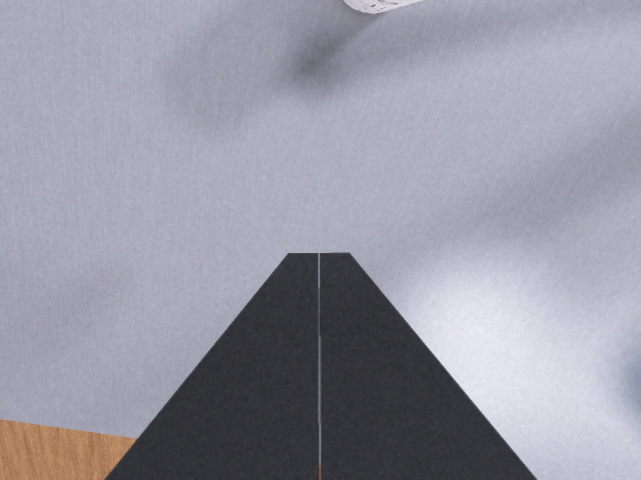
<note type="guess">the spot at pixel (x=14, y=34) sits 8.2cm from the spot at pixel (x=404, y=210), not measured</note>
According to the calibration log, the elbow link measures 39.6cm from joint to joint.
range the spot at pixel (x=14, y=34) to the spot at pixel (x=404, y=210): 28.2cm
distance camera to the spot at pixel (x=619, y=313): 34.7cm
